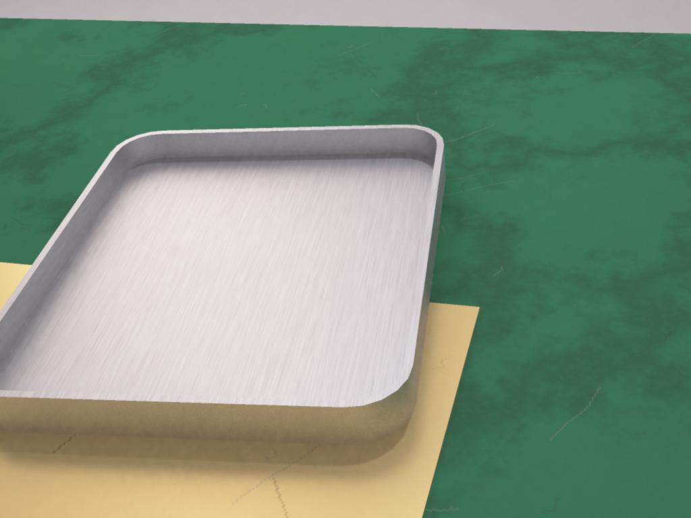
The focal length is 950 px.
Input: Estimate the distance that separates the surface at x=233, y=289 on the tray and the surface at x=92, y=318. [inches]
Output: 1.8 inches.
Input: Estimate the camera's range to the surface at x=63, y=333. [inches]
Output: 11.5 inches.
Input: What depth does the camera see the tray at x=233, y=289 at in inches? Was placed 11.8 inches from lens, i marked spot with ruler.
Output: 11.8 inches.
